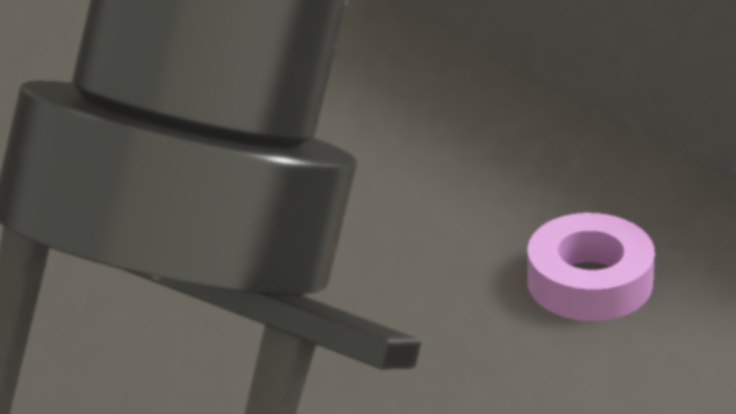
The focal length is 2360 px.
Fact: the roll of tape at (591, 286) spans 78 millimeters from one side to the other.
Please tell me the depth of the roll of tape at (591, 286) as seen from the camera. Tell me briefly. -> The camera is 1448 millimeters from the roll of tape at (591, 286).
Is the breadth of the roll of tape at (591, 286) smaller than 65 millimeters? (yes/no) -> no
